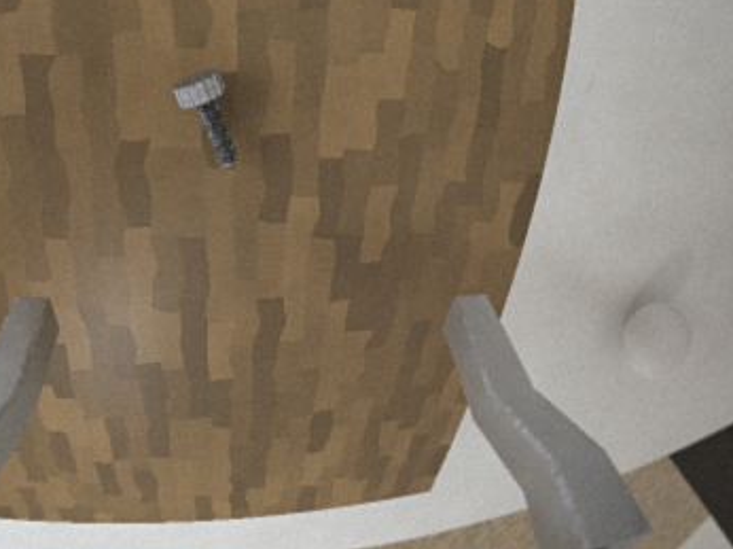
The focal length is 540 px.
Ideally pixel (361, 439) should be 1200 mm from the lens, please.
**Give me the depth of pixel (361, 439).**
around 259 mm

